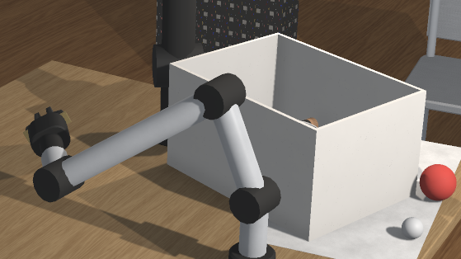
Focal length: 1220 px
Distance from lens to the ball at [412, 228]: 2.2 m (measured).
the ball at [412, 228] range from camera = 2.2 m
